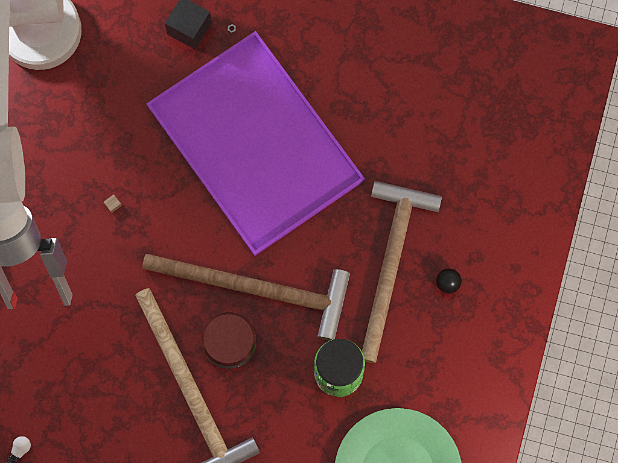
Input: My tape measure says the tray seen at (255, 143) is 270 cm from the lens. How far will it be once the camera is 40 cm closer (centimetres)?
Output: 230 cm
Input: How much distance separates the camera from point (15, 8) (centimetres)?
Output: 250 cm
